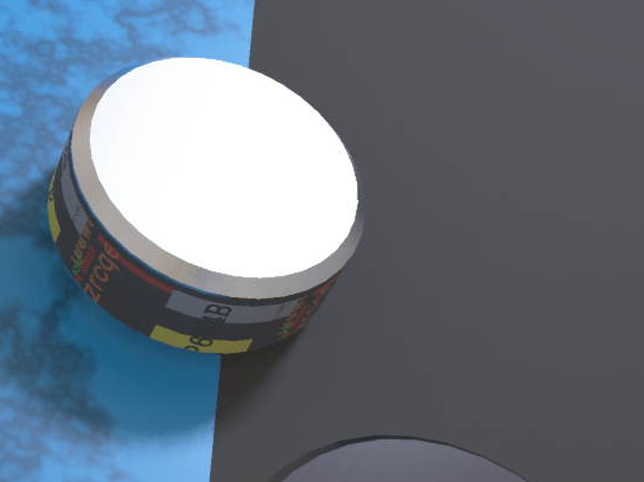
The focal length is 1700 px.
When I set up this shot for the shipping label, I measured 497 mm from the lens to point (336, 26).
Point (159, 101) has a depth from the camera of 409 mm.
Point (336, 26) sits 497 mm from the camera.
